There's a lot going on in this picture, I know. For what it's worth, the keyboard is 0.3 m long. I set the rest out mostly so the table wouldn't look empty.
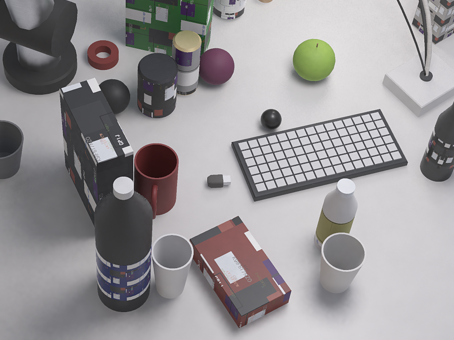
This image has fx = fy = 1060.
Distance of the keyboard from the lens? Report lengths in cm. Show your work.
True size ≈ 30.0 cm, as given
Endpoints: (242, 172), (393, 135)
Size in the image = sqrt((393 - 242)^2 + (172 - 135)^2) = 155 px
Depth = focal length * true size / size in the image = 1060 * 30.0 / 155 = 205.2 cm
